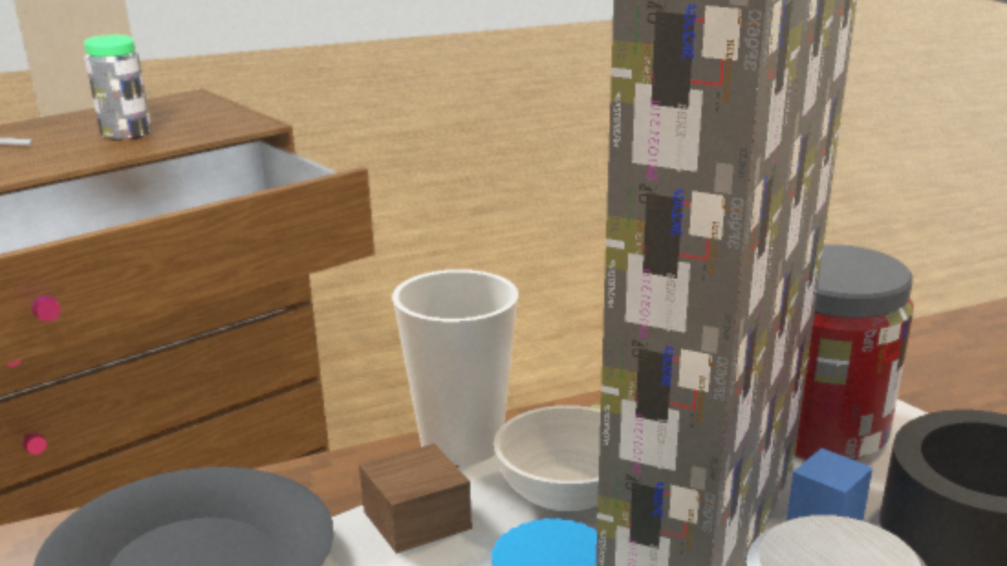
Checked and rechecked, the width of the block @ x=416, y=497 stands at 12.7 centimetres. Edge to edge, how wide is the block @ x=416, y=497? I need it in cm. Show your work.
Real span ~ 12.7 cm (given)
So the width is 12.7 cm.
